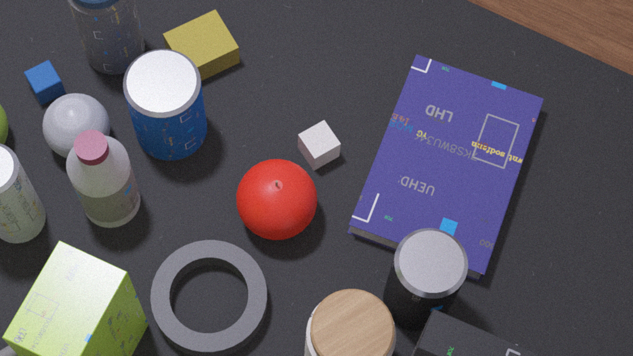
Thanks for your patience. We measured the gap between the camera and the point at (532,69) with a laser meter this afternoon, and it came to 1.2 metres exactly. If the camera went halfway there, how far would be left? It works out to 0.6 metres.
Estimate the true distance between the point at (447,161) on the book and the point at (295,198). Straight line: 0.171 metres.
